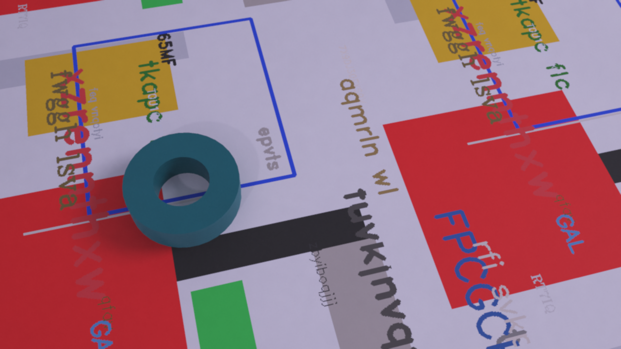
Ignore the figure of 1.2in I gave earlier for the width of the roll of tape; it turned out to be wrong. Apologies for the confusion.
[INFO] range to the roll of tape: 14.2in.
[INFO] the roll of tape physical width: 2.5in.
